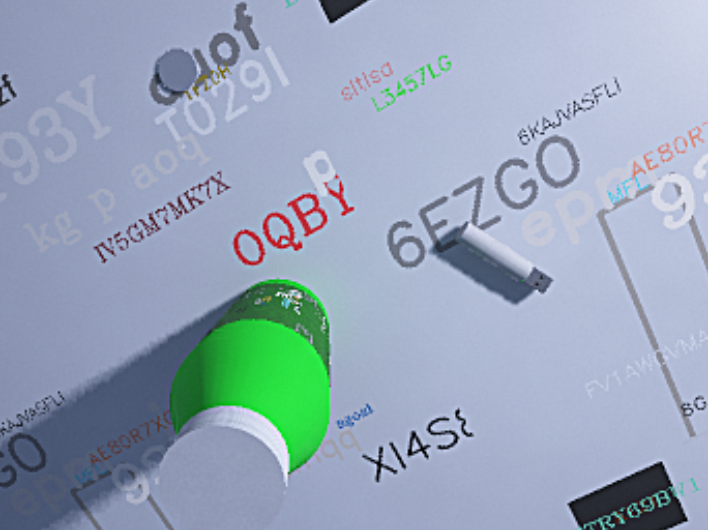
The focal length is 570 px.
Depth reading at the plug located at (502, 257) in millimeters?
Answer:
279
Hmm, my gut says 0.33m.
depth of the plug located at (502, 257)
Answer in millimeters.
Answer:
279
